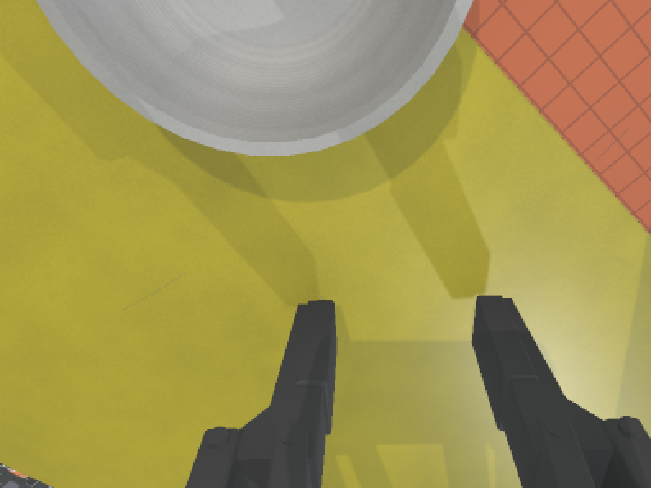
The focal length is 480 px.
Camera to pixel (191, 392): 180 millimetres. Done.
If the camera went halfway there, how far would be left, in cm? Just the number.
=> 9
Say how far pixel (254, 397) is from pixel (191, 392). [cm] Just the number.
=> 2.3
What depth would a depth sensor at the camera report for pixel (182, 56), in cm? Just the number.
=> 11.1
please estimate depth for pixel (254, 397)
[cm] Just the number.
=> 18
